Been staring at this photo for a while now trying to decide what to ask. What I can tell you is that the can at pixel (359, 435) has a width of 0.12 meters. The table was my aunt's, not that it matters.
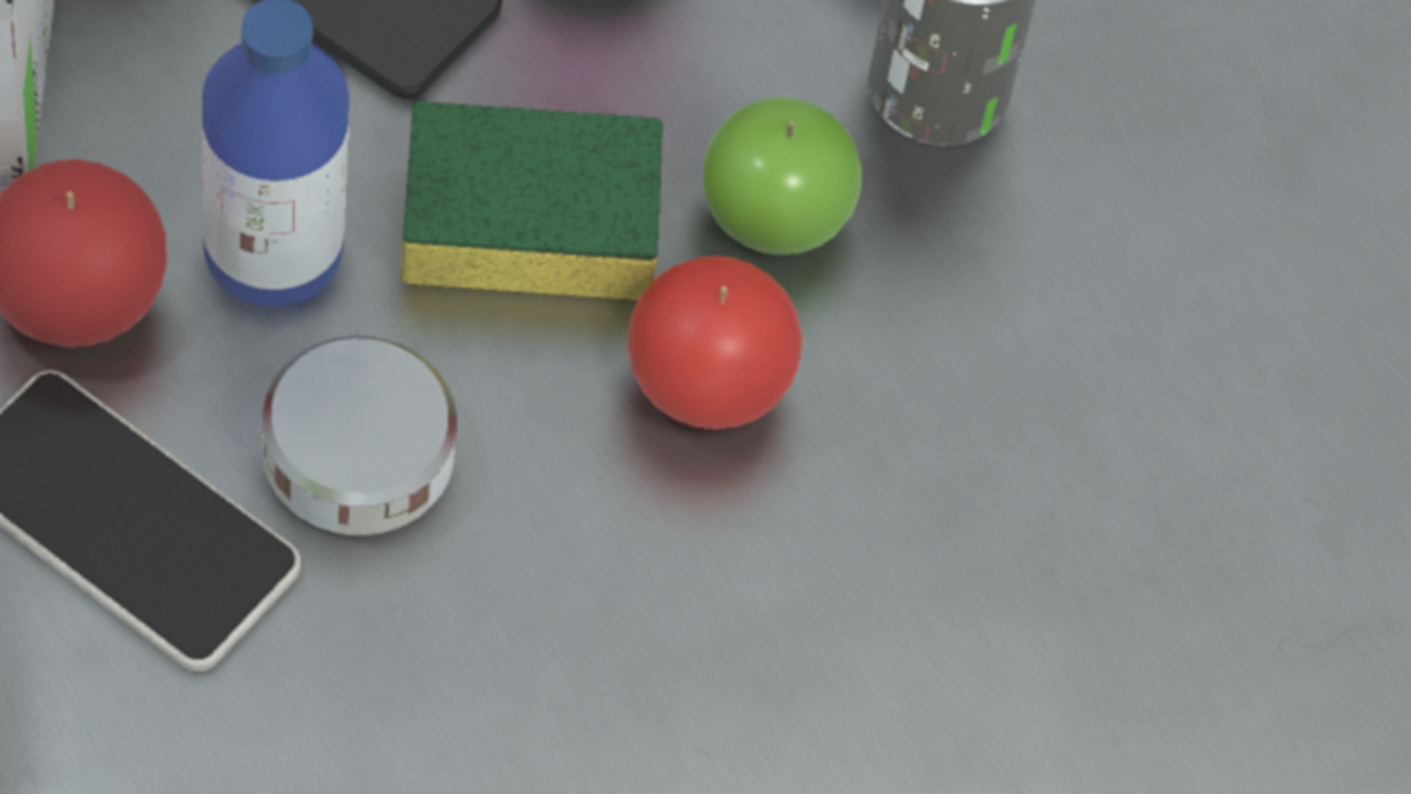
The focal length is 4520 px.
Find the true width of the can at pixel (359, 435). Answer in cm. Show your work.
Real span = 12.0 cm (from the question)
No estimate is needed, so the answer is 12.0 cm.
